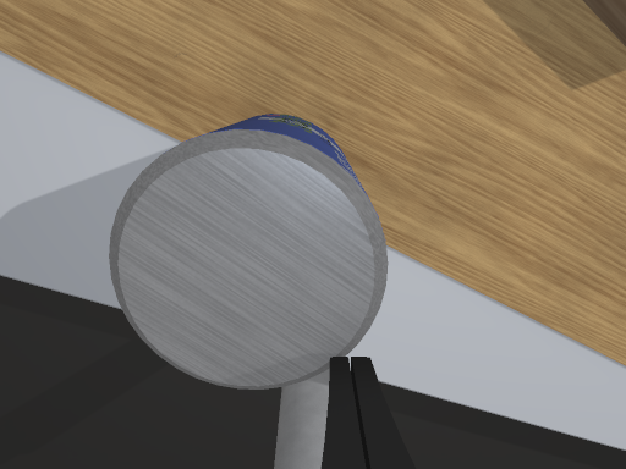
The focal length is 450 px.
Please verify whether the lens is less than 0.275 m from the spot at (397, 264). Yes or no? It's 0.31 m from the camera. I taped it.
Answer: No.
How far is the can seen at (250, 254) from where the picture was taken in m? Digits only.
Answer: 0.15
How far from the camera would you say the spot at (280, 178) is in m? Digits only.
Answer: 0.142
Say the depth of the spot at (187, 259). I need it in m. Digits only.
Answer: 0.15
